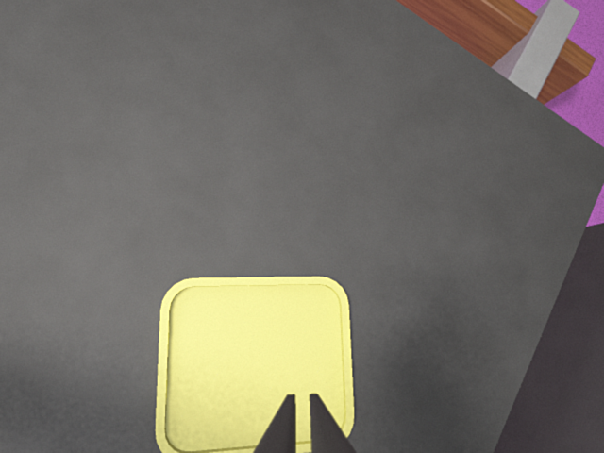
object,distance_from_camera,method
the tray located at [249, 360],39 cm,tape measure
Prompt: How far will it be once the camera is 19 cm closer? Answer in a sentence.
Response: It works out to 20 cm.

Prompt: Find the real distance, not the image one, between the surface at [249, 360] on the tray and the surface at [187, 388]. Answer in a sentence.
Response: I get 6.3 cm.

